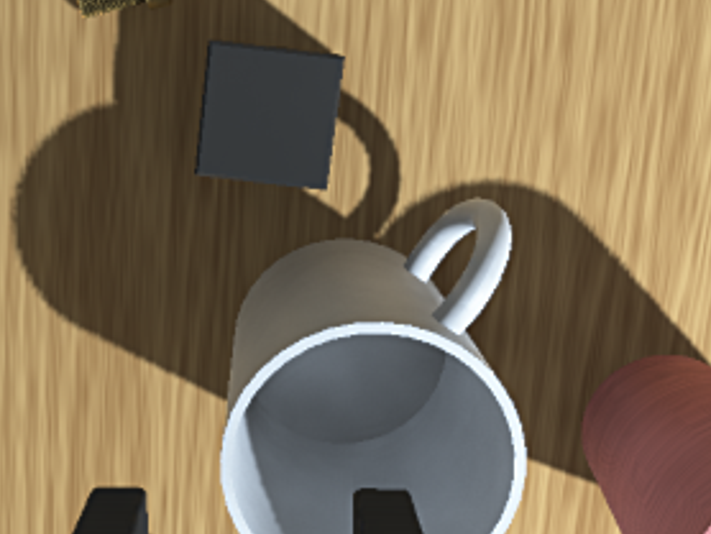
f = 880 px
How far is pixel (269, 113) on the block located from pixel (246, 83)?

12 mm.

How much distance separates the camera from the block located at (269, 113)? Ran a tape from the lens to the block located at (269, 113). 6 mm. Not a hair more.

That 6 mm doesn't fit this picture. I'd estimate 283 mm.

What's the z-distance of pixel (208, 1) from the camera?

314 mm.

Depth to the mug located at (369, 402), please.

356 mm.

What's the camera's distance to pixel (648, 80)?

338 mm.

